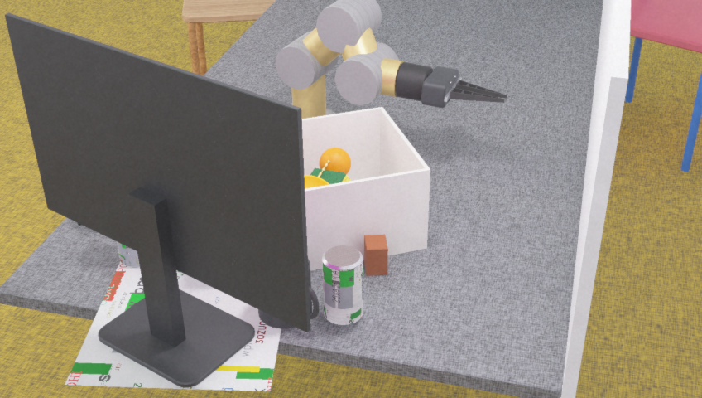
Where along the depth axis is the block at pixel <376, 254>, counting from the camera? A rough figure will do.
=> 1.6 metres
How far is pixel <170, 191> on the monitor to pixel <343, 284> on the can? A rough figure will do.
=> 0.3 metres
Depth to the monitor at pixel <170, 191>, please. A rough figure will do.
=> 1.3 metres
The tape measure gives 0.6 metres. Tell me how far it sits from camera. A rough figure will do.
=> 0.6 metres
